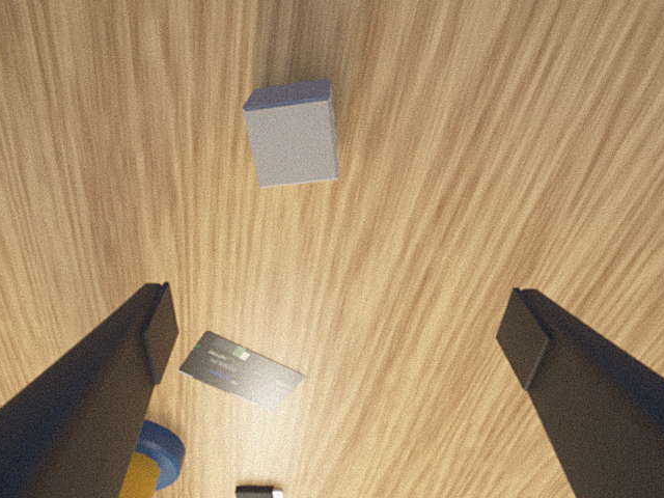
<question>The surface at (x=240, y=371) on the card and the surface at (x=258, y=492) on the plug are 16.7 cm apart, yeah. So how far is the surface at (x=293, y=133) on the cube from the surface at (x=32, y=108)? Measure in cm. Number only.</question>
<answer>14.4</answer>
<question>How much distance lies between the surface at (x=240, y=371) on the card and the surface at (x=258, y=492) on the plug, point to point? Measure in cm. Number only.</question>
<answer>16.7</answer>
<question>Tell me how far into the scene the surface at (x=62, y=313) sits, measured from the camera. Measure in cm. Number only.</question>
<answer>28.6</answer>
